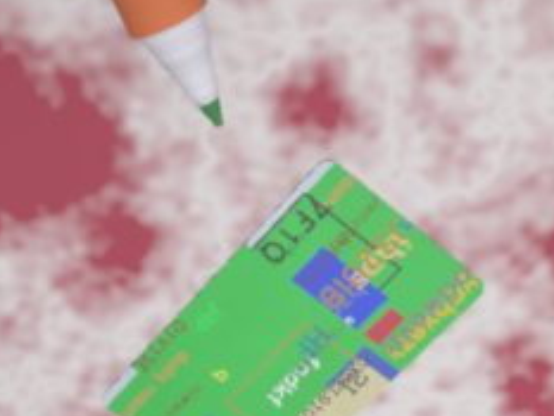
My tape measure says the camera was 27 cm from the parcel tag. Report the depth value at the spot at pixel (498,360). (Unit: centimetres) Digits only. 28.2
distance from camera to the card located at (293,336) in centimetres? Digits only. 27.3
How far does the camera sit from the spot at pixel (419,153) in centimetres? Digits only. 25.7
